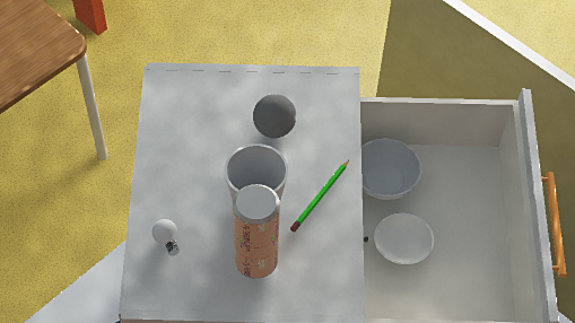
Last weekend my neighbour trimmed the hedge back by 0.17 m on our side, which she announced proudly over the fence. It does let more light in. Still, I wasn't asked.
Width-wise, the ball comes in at 0.05 m.
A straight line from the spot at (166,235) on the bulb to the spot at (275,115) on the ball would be 0.21 m long.
